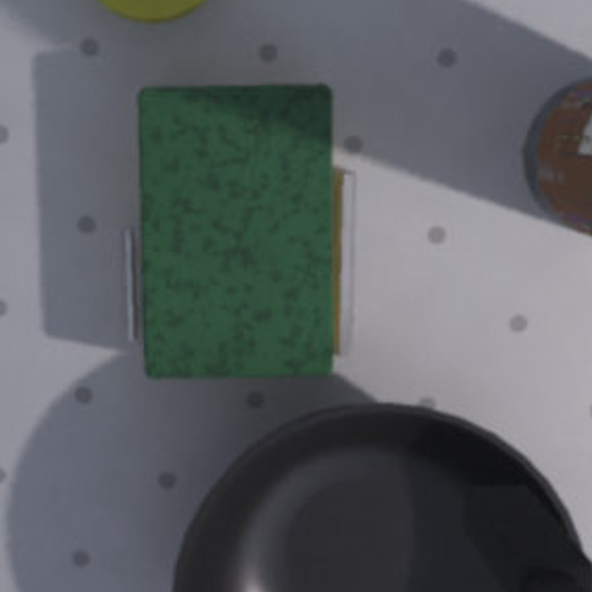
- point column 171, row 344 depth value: 34 cm
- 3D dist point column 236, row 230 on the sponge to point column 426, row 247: 8 cm
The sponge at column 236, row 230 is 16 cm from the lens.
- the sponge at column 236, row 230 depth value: 16 cm
